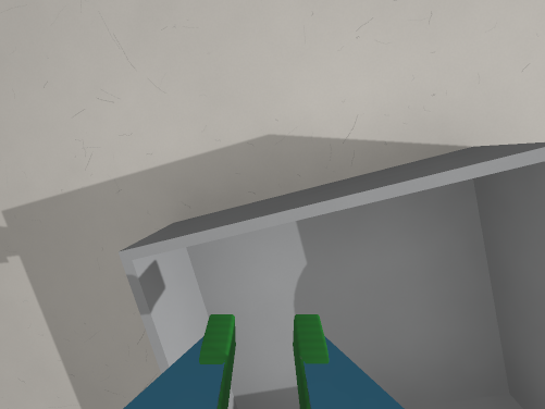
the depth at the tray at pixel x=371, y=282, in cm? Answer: approximately 13.5 cm
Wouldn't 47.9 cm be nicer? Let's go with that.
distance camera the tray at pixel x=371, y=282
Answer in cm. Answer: approximately 13.5 cm
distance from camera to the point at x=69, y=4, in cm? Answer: approximately 12.9 cm
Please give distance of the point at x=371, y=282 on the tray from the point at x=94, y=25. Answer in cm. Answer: approximately 17.7 cm
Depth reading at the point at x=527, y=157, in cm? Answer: approximately 8.2 cm
